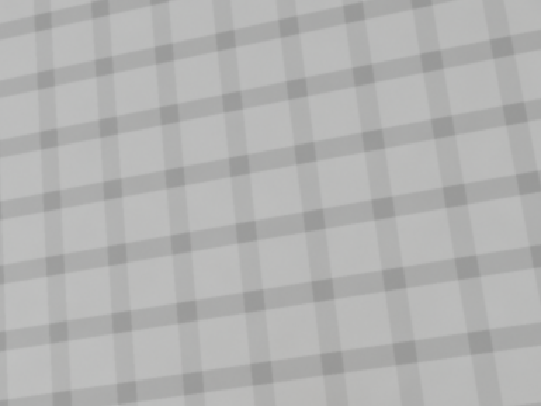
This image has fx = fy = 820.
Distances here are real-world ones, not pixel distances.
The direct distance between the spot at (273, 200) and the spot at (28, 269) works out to 0.091 meters.
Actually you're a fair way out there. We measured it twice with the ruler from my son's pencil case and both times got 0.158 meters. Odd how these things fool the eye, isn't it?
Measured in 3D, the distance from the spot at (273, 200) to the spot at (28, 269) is 0.158 meters.
